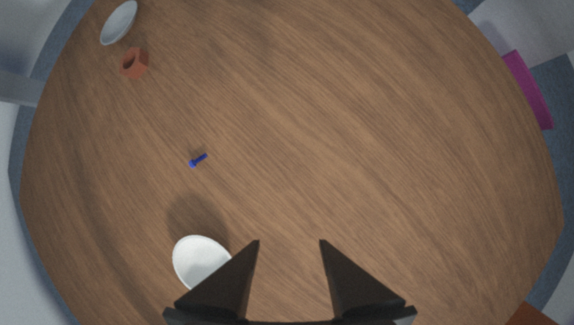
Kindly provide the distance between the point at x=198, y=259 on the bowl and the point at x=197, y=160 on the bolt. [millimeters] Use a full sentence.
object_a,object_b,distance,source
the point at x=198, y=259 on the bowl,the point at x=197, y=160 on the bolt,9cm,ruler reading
In the real scene, the point at x=198, y=259 on the bowl and the point at x=197, y=160 on the bolt are separated by 90 millimetres, point to point.
